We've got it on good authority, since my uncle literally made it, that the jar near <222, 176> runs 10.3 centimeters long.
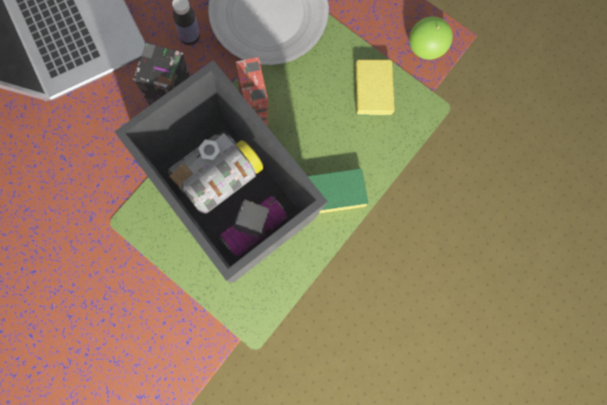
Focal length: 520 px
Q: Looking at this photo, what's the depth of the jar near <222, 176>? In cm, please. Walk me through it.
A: True size = 10.3 cm (from the question)
Opposite edges: (190, 200), (254, 152)
Size in the image = √((254 - 190)² + (200 - 152)²) = 80 px
Distance from the camera = focal length · true size / size in the image = 520 · 10.3 / 80 = 67.0 cm
